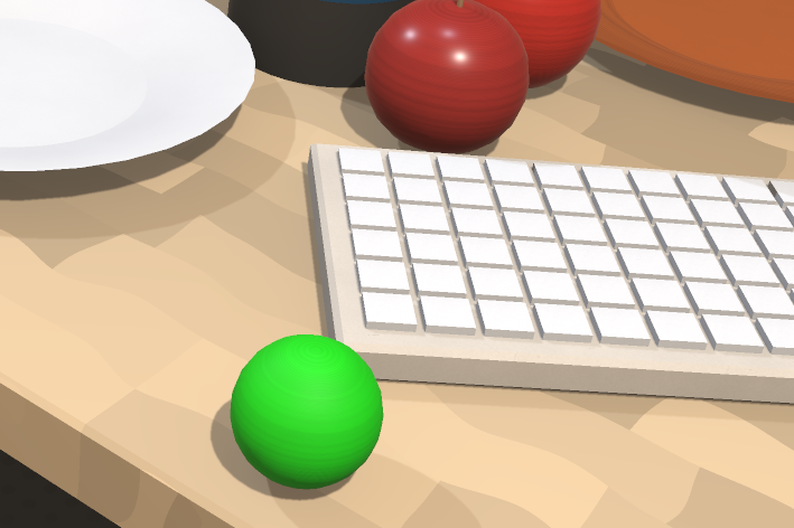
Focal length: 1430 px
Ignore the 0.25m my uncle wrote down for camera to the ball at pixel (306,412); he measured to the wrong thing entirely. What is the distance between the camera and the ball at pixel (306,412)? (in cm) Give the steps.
Actual span ≈ 4.1 cm
Endpoints: (231, 411), (382, 411)
Apparent span = 382 − 231 = 151 px
Depth = focal length × actual span ÷ apparent span = 1430 × 4.1 ÷ 151 = 38.8 cm
